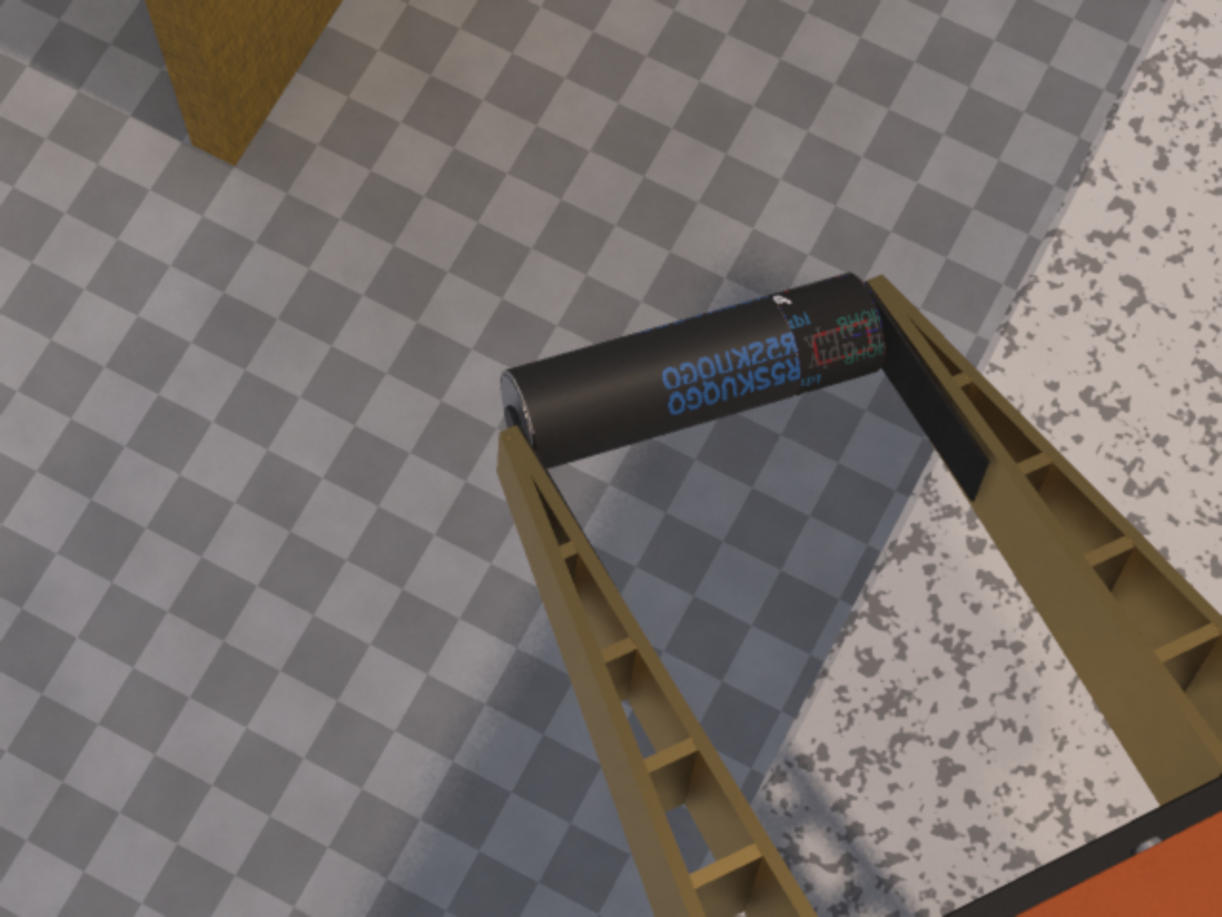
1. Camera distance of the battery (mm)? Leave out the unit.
427
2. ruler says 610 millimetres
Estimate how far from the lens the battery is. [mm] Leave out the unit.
610
